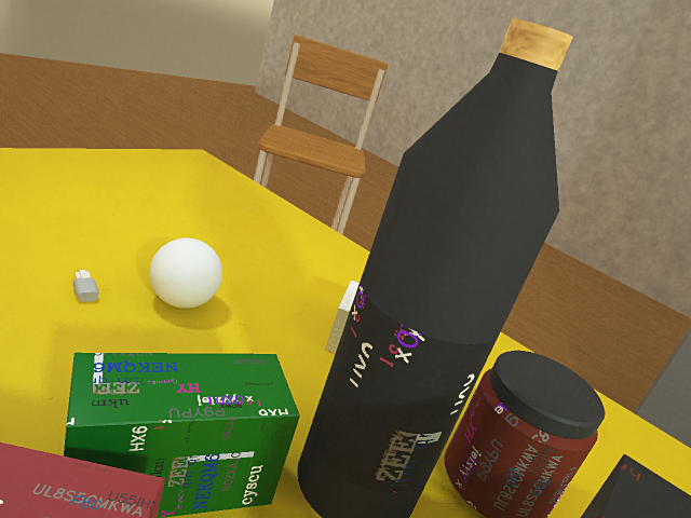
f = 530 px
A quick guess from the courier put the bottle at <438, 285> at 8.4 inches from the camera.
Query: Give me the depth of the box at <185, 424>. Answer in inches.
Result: 11.1
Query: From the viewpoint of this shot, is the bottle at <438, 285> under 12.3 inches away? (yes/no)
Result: yes
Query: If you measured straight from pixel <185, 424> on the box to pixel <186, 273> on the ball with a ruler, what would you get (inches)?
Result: 8.3
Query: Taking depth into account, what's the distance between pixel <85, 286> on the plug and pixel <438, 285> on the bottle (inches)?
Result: 13.8
